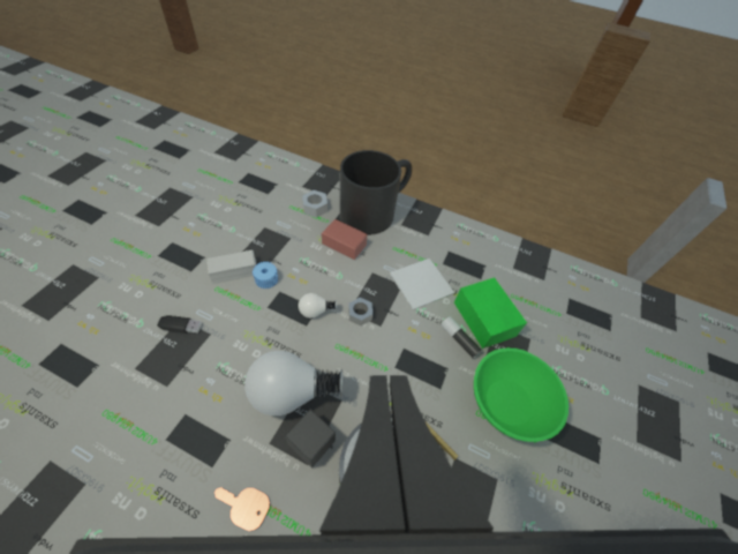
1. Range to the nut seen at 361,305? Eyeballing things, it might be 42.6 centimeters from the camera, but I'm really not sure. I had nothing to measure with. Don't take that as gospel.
43.2 centimeters
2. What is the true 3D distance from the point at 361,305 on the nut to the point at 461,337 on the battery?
11.6 centimeters
